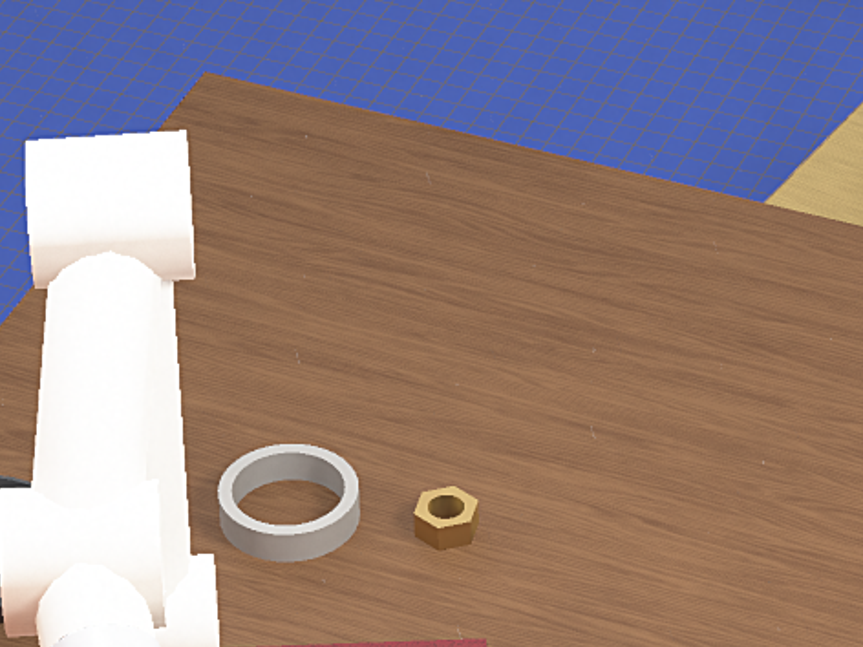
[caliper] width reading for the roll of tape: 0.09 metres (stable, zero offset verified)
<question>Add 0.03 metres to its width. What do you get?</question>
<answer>0.12 metres</answer>
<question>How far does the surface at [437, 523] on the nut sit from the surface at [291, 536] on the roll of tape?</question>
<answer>0.09 metres</answer>
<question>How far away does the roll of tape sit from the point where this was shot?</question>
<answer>3.23 metres</answer>
